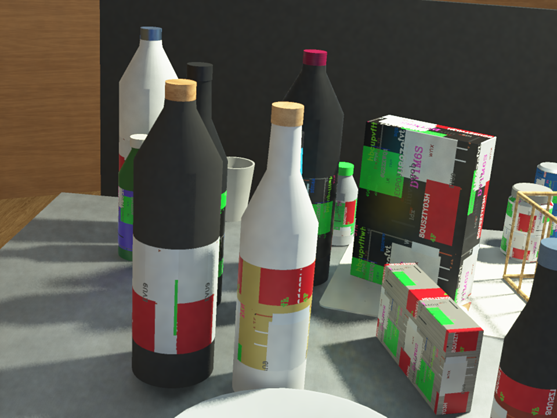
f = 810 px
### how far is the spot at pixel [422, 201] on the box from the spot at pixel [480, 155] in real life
They're about 3.8 inches apart.

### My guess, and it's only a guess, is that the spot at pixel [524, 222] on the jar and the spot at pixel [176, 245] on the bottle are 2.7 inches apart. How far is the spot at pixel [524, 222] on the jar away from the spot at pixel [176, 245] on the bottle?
24.8 inches or so.

